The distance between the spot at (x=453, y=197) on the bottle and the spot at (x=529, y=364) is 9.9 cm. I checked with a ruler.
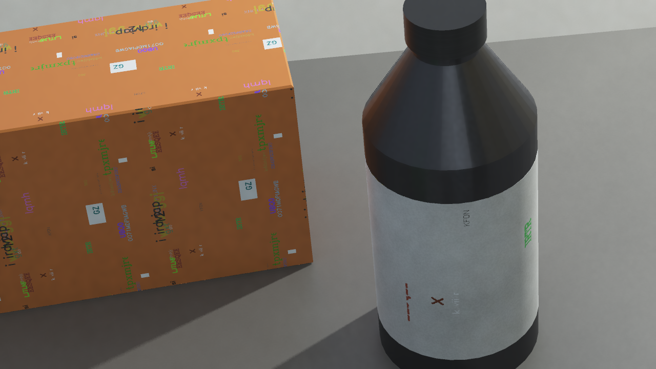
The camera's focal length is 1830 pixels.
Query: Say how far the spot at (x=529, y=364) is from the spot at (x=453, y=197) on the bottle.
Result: 9.9 cm
